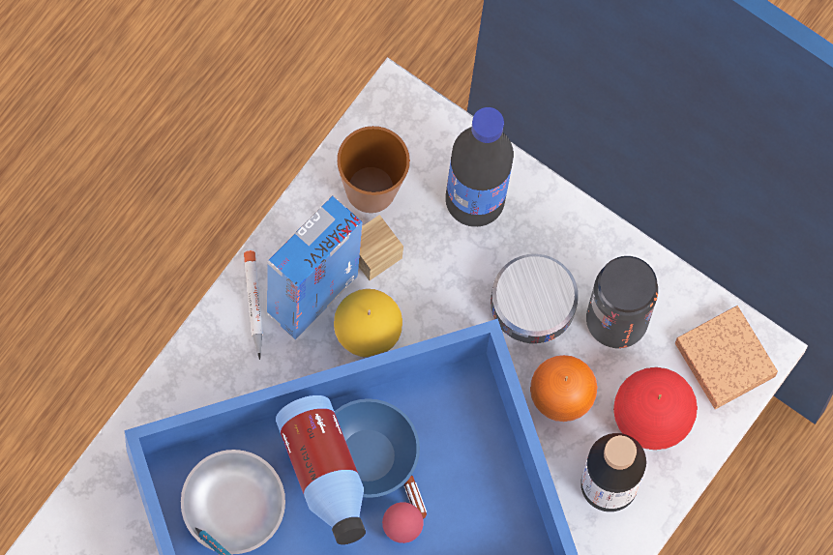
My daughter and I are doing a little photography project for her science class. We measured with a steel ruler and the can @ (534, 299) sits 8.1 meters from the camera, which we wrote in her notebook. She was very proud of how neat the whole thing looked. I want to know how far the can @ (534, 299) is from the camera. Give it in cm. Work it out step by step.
Distance = 810.0 cm, as given
So the depth is 810.0 cm.
